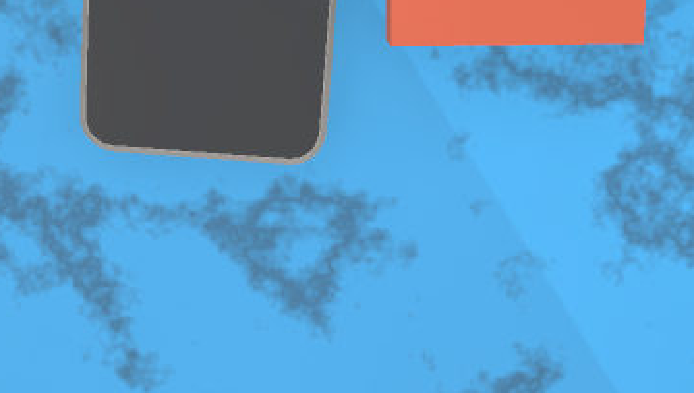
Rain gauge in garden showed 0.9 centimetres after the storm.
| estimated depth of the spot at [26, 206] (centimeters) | 33.1 |
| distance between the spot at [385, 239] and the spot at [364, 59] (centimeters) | 5.4 |
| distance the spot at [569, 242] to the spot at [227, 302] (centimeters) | 10.3 |
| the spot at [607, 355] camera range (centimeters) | 34.6 |
